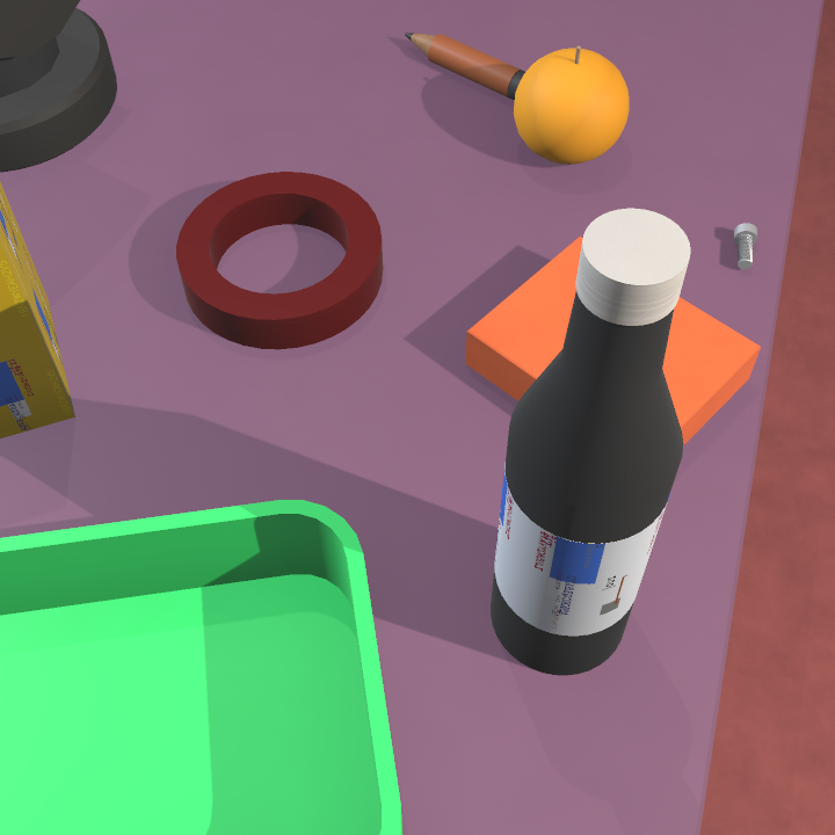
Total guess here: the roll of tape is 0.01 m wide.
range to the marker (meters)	0.71
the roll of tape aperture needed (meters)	0.11
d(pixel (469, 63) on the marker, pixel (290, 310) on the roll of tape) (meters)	0.24
